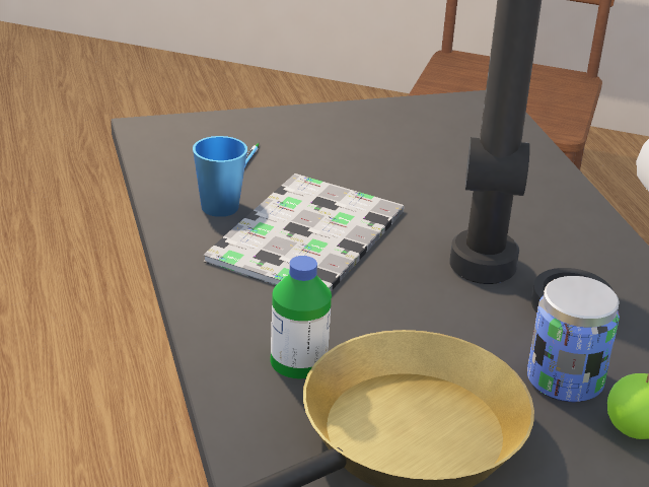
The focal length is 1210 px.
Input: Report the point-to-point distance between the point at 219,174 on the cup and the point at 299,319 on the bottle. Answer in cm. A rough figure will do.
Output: 35cm
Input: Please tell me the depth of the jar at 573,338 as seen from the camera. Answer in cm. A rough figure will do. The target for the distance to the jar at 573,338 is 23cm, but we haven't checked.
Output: 128cm
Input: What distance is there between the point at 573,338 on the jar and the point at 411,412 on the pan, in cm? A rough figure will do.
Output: 19cm
